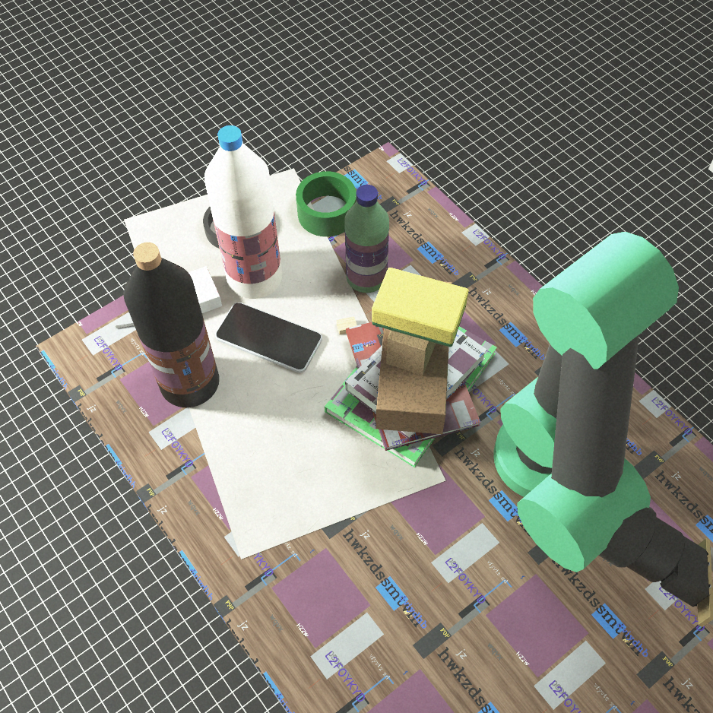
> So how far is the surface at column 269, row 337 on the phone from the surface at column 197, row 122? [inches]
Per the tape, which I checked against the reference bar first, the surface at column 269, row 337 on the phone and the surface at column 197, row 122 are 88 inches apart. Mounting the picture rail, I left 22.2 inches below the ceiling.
88 inches.
